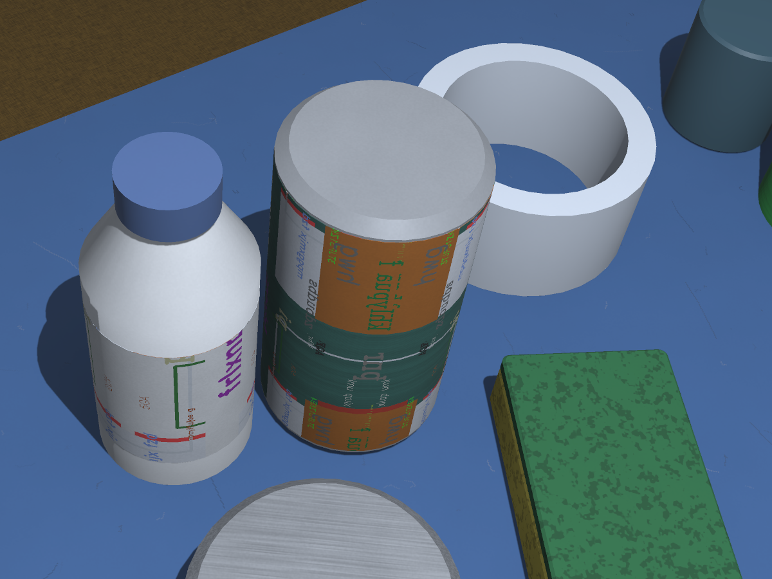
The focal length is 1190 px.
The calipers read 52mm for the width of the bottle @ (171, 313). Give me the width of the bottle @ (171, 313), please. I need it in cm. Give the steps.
Real size ≈ 5.2 cm (from the question)
No estimate is needed, so the answer is 5.2 cm.
